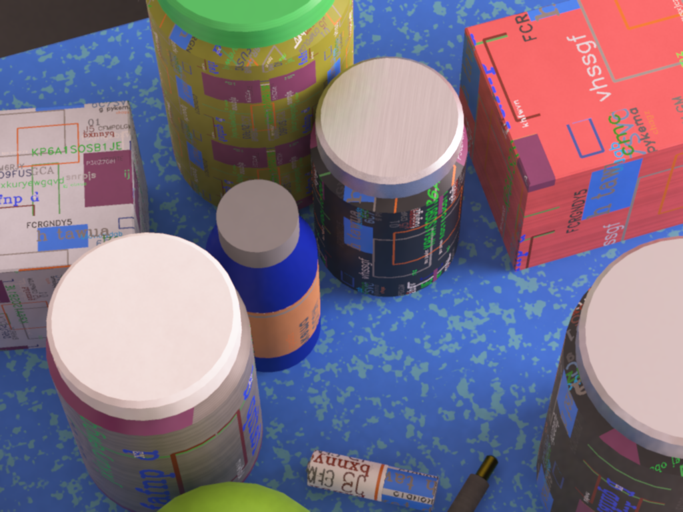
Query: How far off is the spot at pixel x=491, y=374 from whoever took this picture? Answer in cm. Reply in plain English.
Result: Relative to the camera, the spot at pixel x=491, y=374 sits at a depth of 77.2 centimeters.
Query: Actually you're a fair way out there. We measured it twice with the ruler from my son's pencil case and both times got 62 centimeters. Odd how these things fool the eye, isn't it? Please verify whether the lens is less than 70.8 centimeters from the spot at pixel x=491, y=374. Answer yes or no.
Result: Yes
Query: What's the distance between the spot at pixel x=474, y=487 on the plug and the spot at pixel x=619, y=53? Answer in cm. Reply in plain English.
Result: A straight line from the spot at pixel x=474, y=487 on the plug to the spot at pixel x=619, y=53 would be 14.4 centimeters long.
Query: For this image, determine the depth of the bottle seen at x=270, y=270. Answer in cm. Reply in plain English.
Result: Relative to the camera, the bottle seen at x=270, y=270 sits at a depth of 56.5 centimeters.
